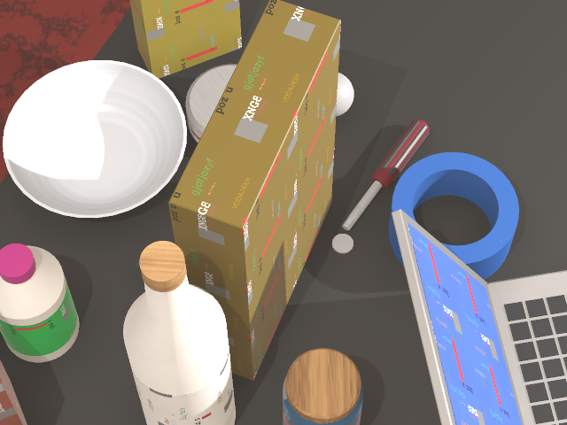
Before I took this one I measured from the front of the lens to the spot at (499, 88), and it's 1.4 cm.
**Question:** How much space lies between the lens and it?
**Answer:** It looks closer to 1.35 m, so I'd double-check that 1.4 cm.

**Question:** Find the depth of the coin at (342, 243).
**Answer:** 1.27 m

